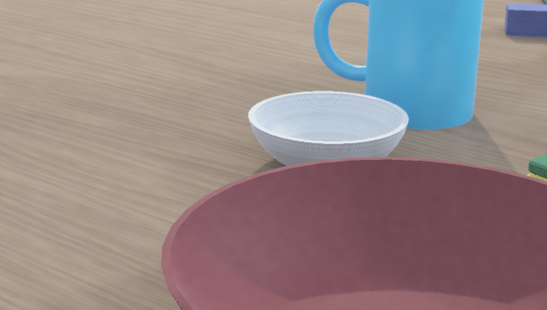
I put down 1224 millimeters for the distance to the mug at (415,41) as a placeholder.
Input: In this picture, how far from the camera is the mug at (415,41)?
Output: approximately 554 millimeters
